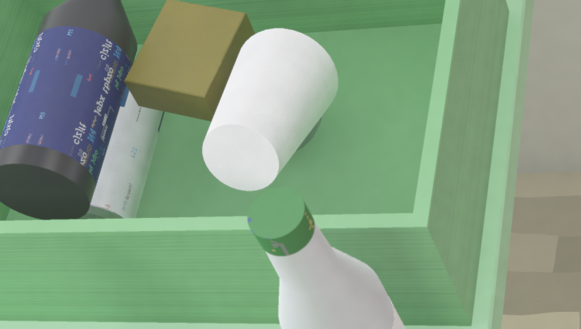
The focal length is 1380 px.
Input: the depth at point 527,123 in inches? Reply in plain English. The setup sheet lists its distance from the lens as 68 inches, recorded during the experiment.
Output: Point 527,123 has a depth from the camera of 68 inches.
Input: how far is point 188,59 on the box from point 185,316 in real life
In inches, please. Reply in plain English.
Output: Measured in 3D, the distance from point 188,59 on the box to point 185,316 is 7.3 inches.
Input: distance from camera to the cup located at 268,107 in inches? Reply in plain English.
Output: Along the camera's viewing axis, the cup located at 268,107 is 35.4 inches out.
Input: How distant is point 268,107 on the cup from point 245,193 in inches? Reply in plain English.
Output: A straight line from point 268,107 on the cup to point 245,193 would be 6.4 inches long.
